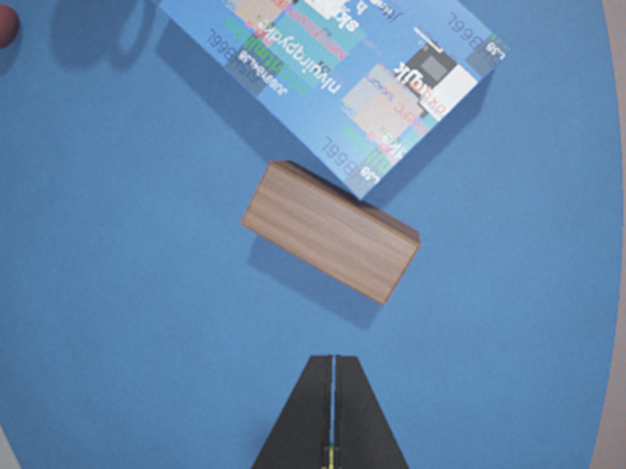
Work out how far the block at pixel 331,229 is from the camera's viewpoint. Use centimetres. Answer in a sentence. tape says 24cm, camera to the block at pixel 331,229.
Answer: Relative to the camera, the block at pixel 331,229 sits at a depth of 24cm.
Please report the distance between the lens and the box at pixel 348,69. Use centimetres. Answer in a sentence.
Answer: Measured from the camera, the box at pixel 348,69 is 22.4cm away.
